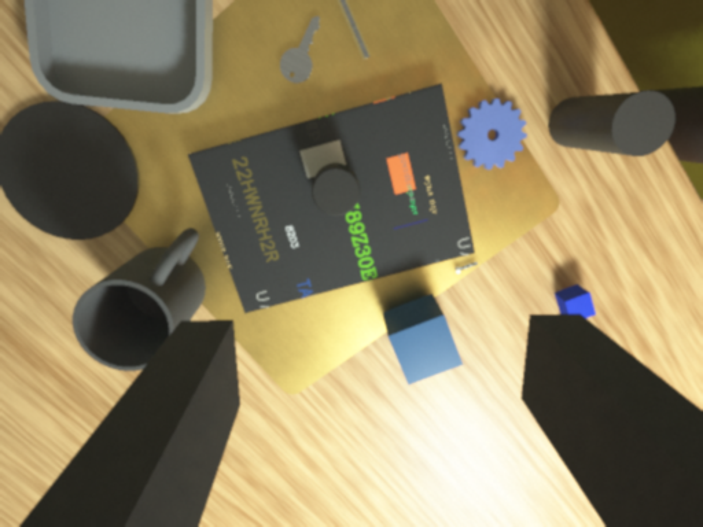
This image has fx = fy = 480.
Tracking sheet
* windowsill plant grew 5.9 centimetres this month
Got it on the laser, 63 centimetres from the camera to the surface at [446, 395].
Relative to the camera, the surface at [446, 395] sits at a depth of 63 centimetres.
